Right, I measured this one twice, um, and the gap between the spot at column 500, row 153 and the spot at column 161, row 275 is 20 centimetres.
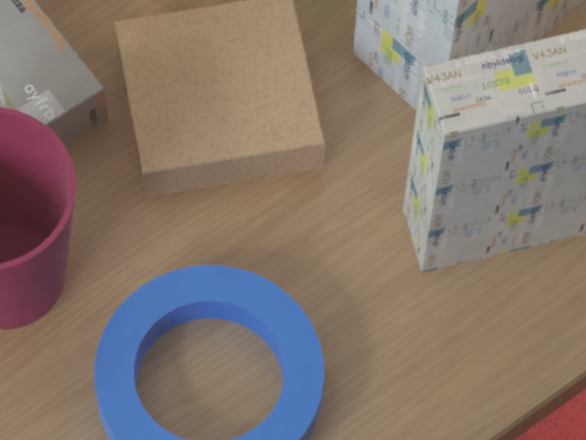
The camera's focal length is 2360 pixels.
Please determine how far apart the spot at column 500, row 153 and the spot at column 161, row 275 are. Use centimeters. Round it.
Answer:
20 centimetres.
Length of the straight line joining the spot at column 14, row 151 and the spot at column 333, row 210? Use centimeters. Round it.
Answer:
18 centimetres.
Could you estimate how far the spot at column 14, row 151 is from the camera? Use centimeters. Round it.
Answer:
120 centimetres.
